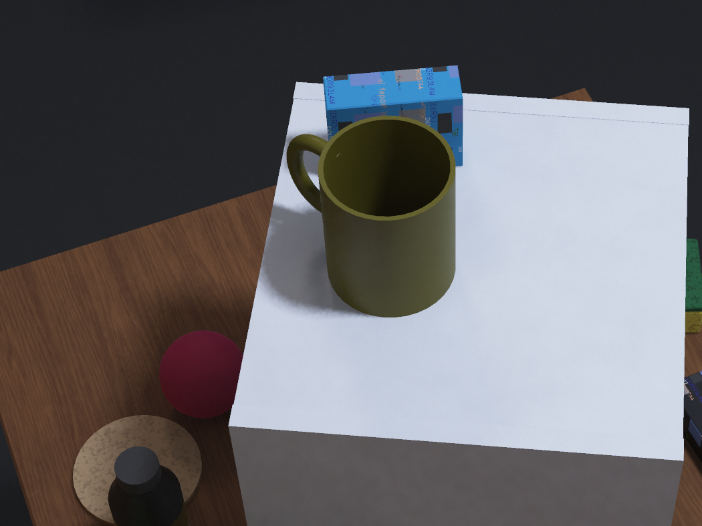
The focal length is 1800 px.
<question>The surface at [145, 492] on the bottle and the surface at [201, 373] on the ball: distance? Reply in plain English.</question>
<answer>It comes to 144 mm.</answer>
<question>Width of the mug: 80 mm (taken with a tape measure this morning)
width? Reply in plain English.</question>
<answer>80 mm wide.</answer>
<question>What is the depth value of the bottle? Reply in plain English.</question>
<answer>1217 mm.</answer>
